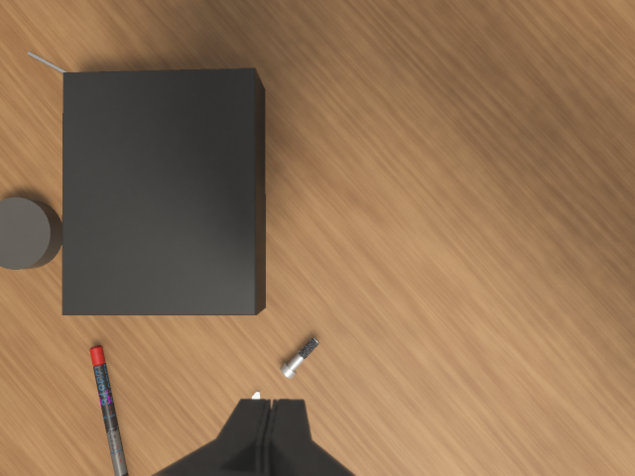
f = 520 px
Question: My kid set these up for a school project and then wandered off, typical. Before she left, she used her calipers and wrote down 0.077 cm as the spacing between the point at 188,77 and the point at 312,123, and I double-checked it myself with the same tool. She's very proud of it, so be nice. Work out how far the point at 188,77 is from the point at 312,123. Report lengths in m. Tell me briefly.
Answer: It looks closer to 0.077 m, so I'd double-check that 0.077 cm.

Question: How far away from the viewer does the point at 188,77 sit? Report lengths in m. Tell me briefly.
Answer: I'd estimate 0.275 m.

